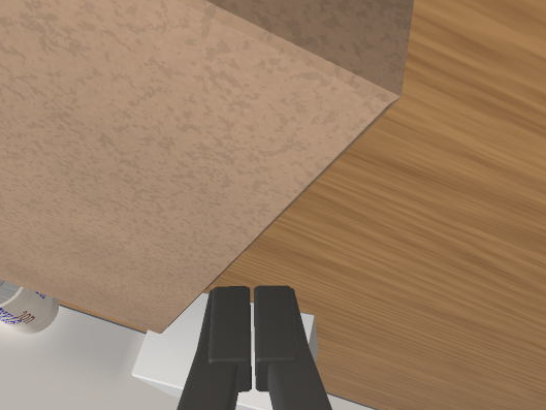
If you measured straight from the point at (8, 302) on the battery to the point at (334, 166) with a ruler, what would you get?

20.4 cm.

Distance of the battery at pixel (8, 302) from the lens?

22.2 cm.

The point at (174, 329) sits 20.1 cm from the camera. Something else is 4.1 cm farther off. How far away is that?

24.2 cm.

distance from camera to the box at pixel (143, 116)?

5.7 cm.

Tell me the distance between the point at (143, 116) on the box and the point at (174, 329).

16.3 cm.

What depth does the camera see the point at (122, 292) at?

14.1 cm.

